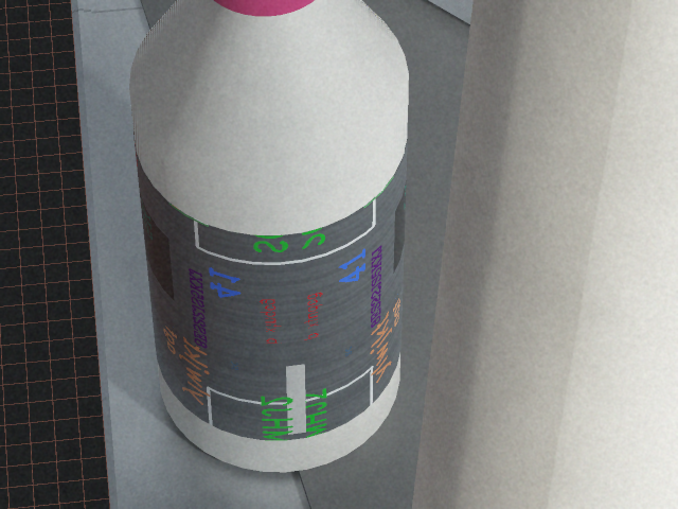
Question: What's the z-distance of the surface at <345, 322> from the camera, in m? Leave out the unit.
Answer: 0.618

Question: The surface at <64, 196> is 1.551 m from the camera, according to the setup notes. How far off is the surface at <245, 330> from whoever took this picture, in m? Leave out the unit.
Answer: 0.612

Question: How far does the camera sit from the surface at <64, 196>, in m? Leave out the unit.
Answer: 1.551

